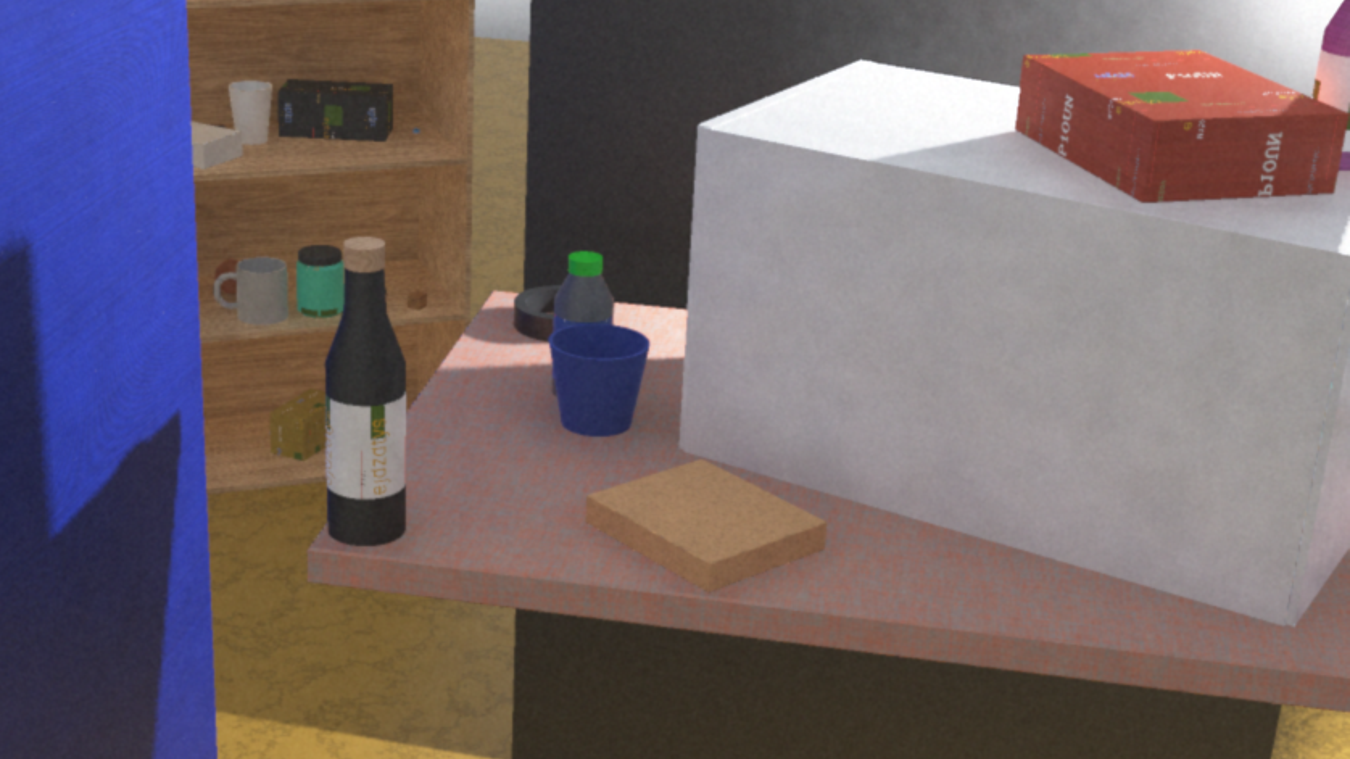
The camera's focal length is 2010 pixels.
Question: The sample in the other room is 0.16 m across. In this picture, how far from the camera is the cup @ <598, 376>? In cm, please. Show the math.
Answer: True span ≈ 7.4 cm
Edge pixels: (554, 380), (641, 380)
Apparent span = 641 − 554 = 87 px
Depth = focal length × true span / apparent span = 2010 × 7.4 / 87 = 171.0 cm
